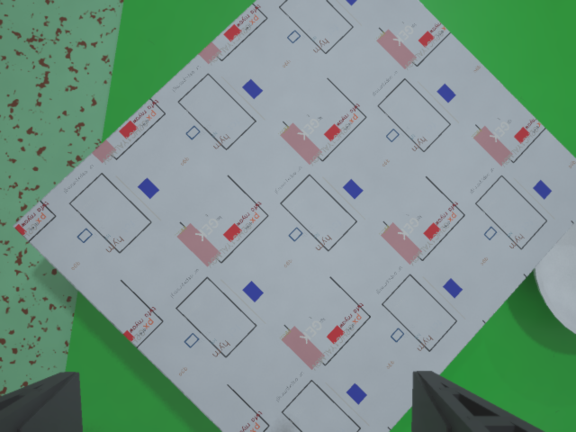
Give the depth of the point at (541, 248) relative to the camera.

0.226 m from the camera.

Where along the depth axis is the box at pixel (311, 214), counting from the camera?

Close to 0.217 m.

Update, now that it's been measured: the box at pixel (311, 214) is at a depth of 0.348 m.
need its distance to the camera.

No need to estimate: it's 0.348 m.

